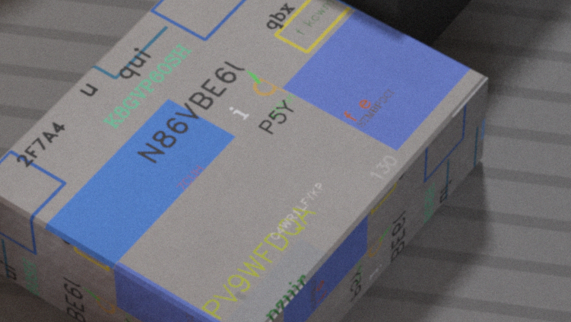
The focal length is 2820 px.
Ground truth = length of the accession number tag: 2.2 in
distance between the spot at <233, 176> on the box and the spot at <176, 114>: 0.8 in
